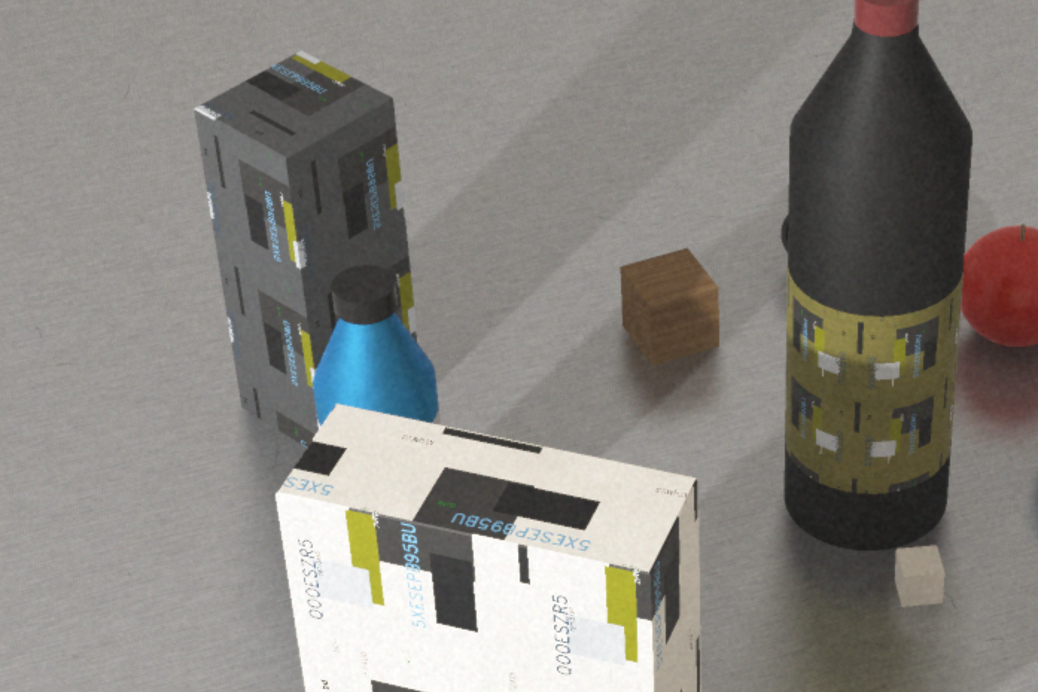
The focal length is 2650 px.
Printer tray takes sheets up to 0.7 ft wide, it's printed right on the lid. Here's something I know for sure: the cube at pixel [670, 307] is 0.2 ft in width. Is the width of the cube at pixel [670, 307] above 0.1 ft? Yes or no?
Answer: yes
